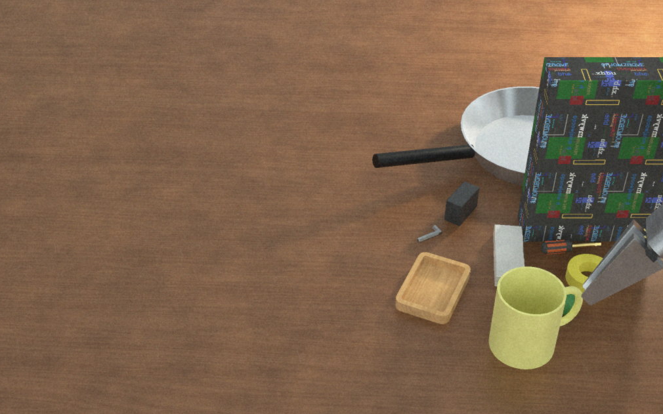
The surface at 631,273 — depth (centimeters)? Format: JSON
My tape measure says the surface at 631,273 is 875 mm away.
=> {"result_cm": 87.5}
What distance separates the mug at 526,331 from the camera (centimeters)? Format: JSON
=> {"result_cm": 96.3}
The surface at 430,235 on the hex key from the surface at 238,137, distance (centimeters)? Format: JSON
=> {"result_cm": 31.4}
